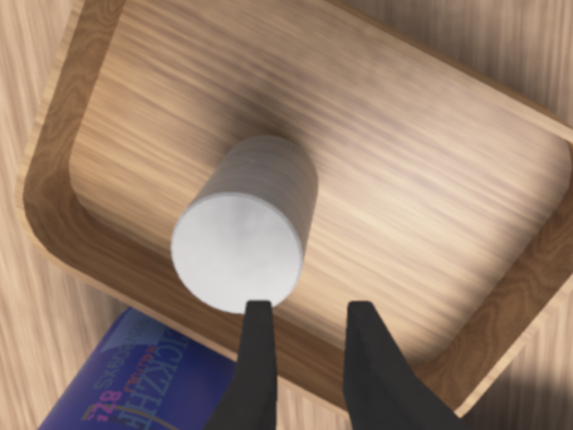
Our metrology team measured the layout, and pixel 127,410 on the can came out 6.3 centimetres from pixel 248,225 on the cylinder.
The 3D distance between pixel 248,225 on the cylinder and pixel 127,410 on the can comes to 6.3 centimetres.
